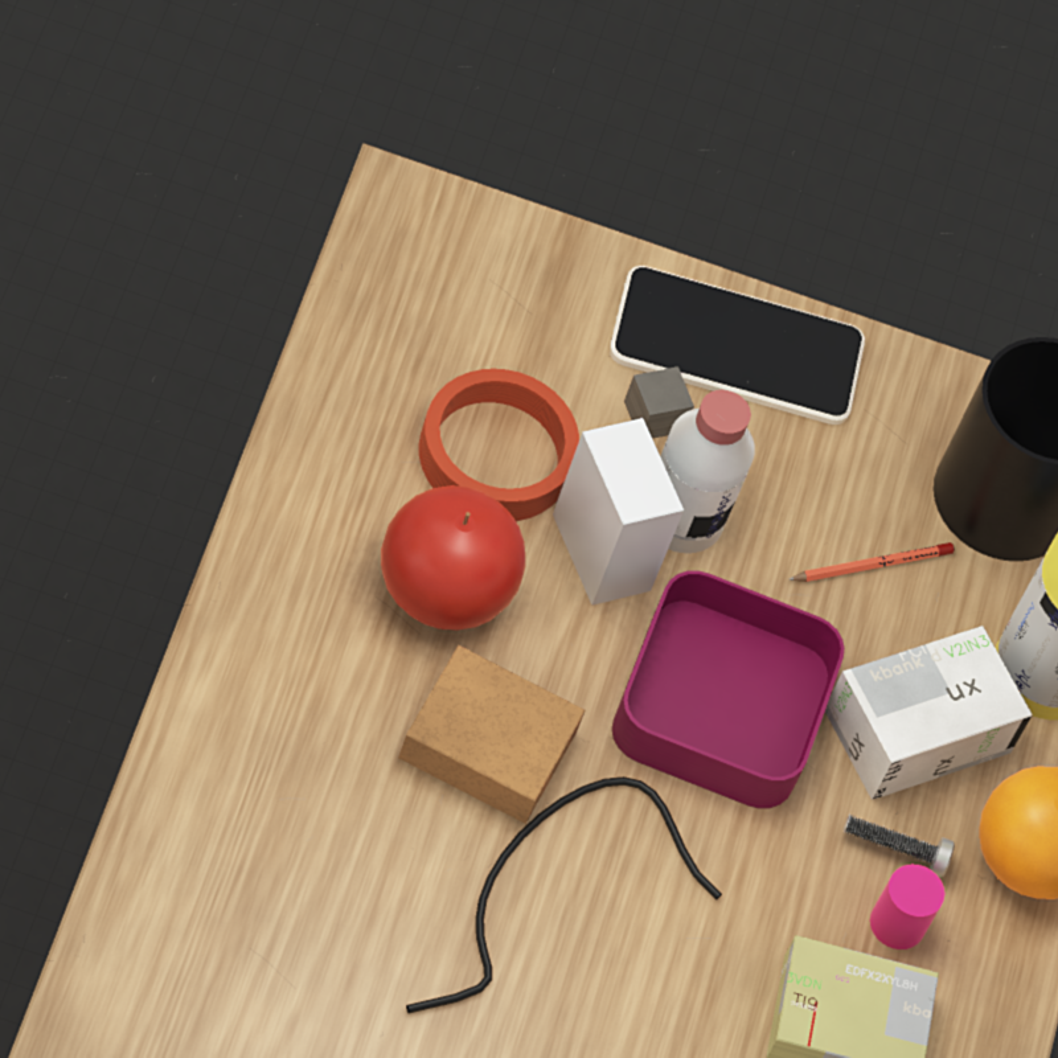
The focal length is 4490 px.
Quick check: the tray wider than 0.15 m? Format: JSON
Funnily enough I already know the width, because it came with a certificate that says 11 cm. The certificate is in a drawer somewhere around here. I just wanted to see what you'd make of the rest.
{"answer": false}
